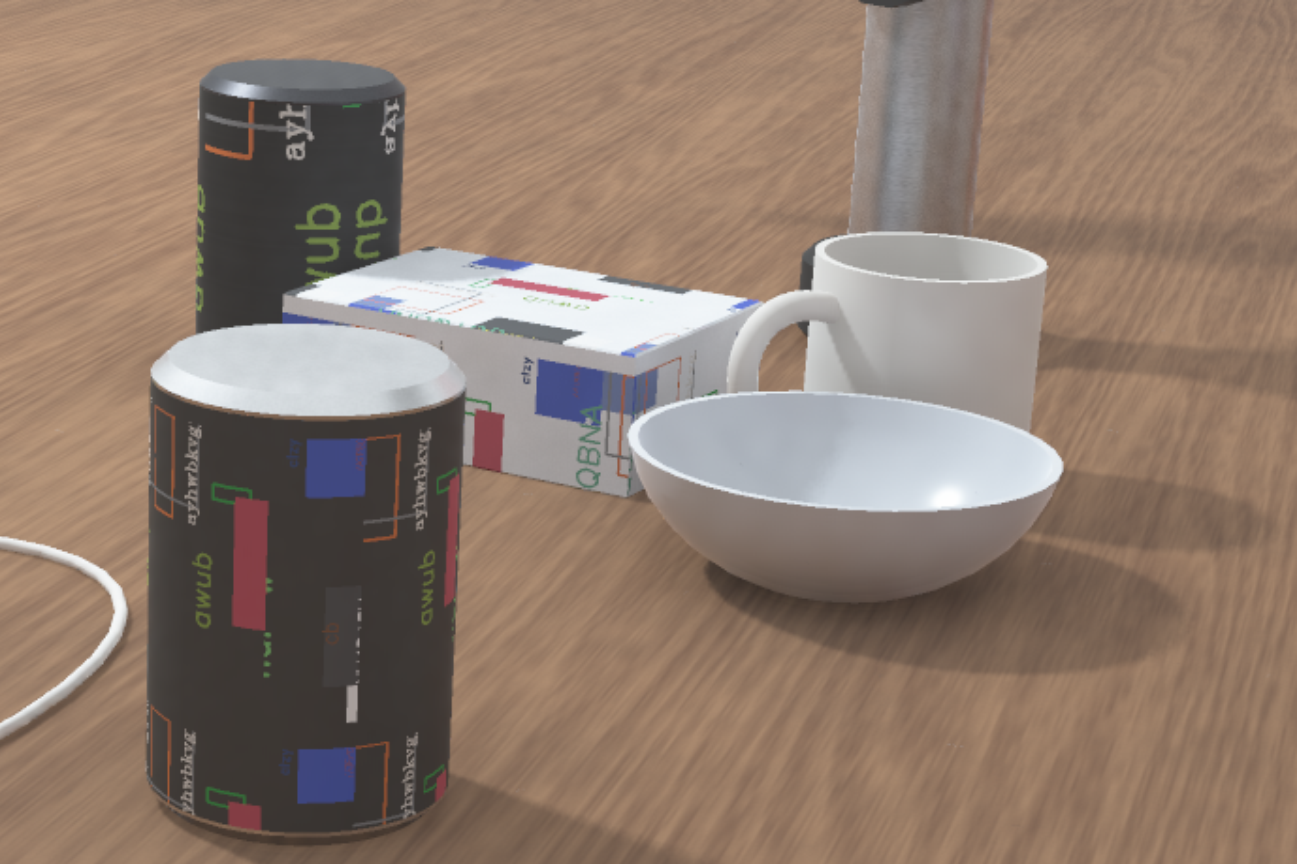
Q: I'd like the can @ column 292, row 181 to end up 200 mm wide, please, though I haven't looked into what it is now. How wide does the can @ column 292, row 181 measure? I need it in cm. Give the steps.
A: Depth ≈ 110.7 cm
Opposite edges: (199, 195), (400, 199)
Size in pixels = √((400 − 199)² + (199 − 195)²) = 201 px
Focal length ≈ 3100 px
True size = depth × size in pixels ÷ focal length = 110.7 × 201 ÷ 3100 = 7.2 cm
